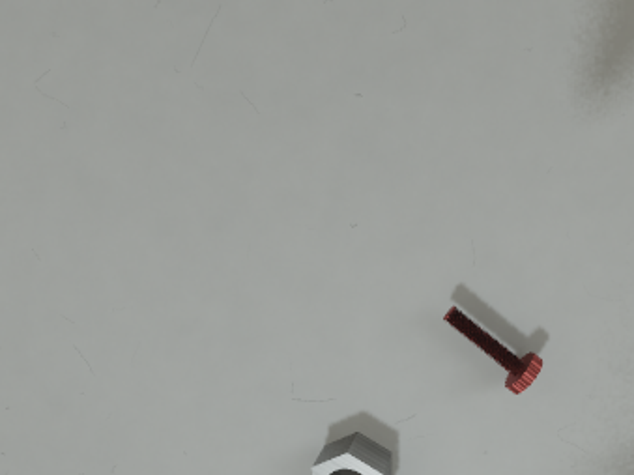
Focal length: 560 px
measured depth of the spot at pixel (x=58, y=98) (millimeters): 209
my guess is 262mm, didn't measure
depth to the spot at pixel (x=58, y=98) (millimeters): 209
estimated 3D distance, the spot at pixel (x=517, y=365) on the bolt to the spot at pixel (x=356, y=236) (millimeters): 67
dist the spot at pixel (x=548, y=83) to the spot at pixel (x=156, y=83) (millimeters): 121
